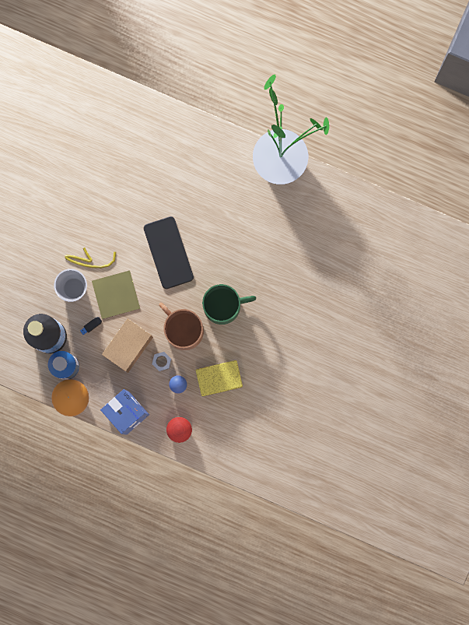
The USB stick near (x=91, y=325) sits 4.3m from the camera.
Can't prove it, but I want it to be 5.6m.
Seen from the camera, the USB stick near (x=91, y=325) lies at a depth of 4.3m.
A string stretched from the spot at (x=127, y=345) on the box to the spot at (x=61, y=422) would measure 1.1m.
